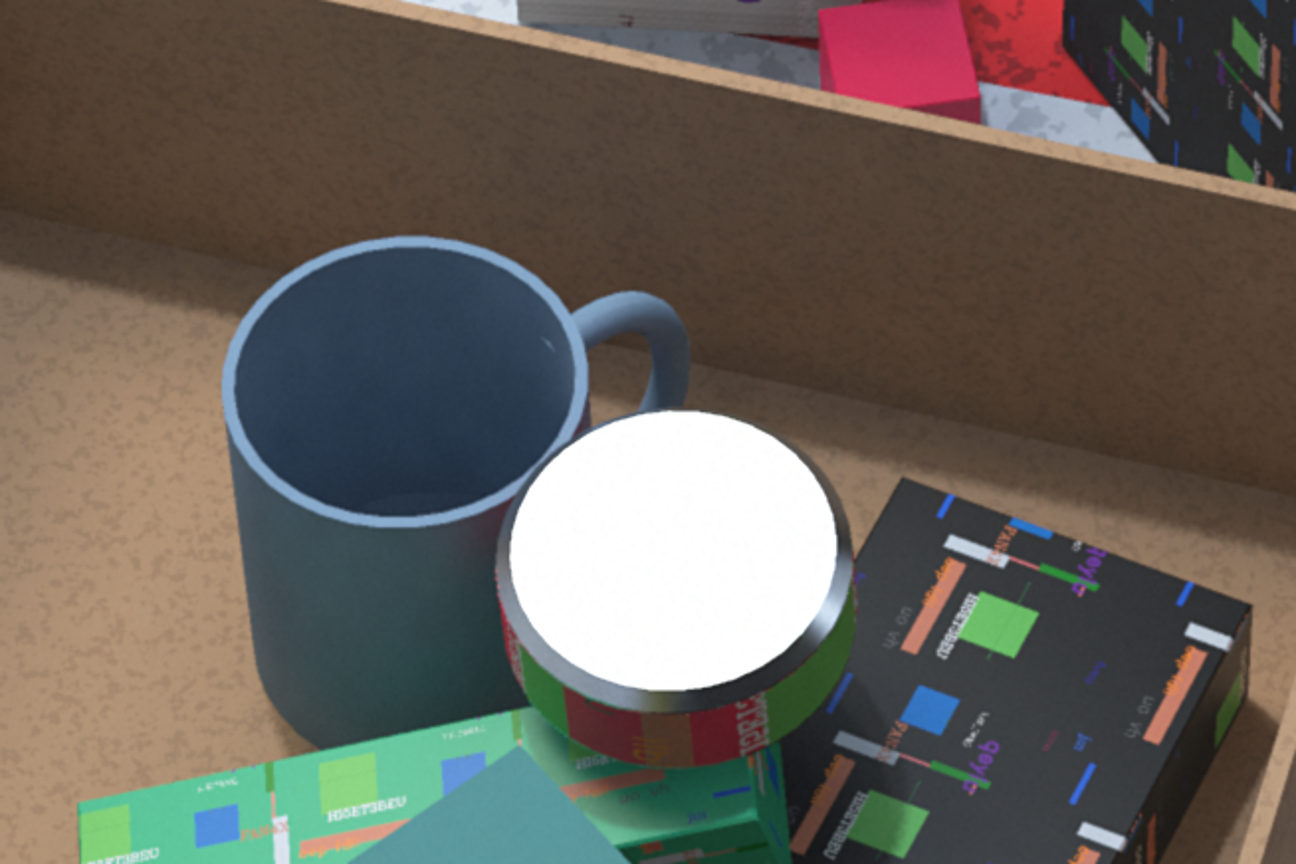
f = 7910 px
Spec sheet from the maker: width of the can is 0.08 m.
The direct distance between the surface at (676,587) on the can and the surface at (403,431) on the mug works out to 0.15 m.
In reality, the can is 0.08 m wide.
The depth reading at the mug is 1.9 m.
